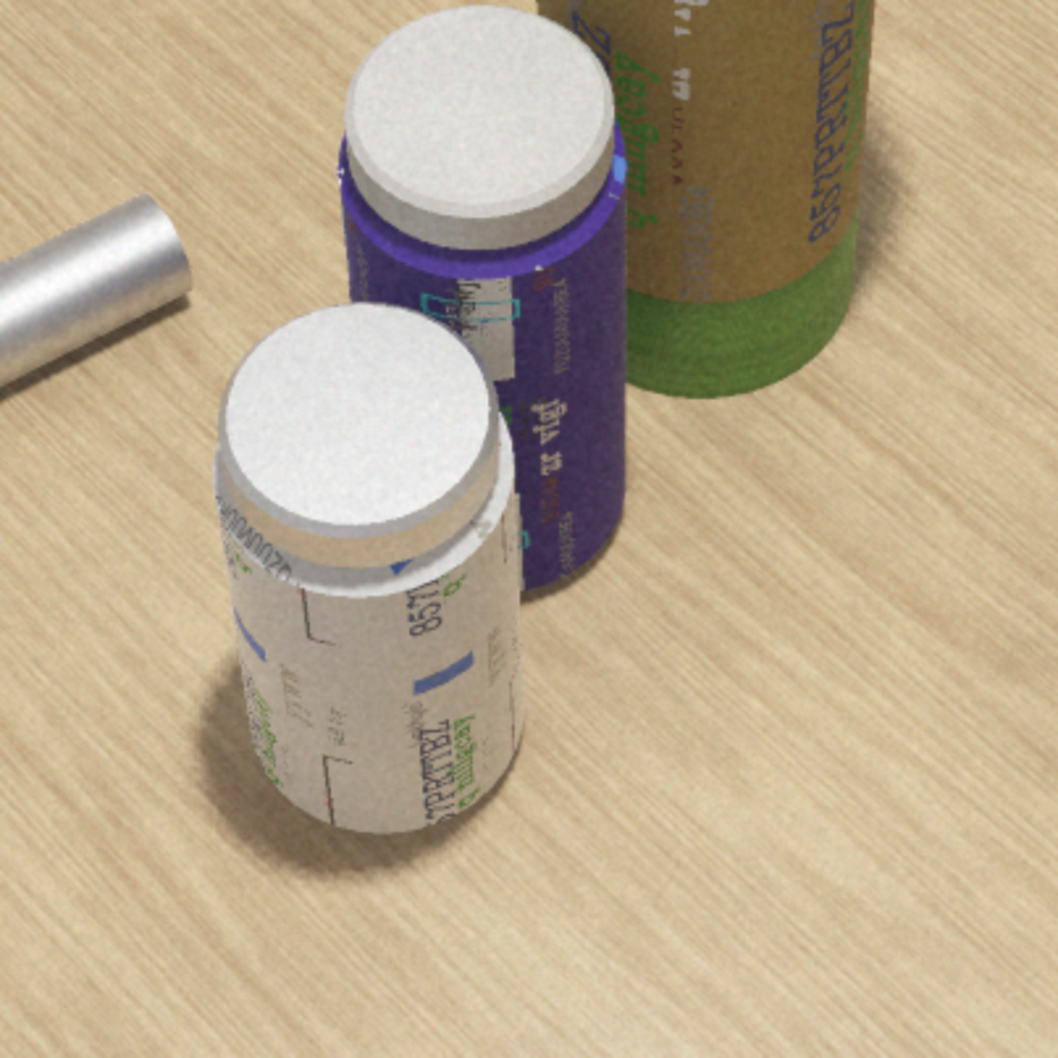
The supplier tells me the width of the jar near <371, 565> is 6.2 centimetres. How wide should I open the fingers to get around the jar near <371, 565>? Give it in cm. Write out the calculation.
True size = 6.2 cm (as stated)
So the width is 6.2 cm.
